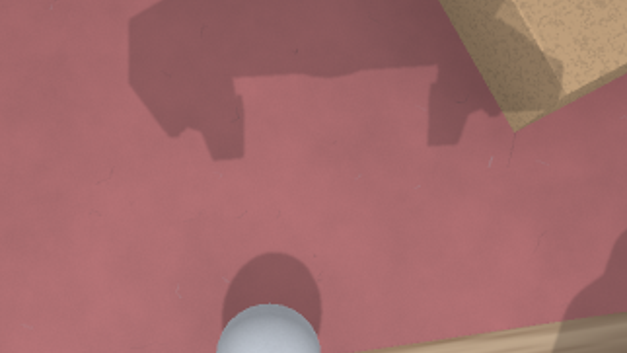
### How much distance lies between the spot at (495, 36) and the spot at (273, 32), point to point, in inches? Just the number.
4

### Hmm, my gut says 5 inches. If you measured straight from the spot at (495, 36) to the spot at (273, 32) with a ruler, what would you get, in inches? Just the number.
4

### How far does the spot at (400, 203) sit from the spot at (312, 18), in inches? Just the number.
4

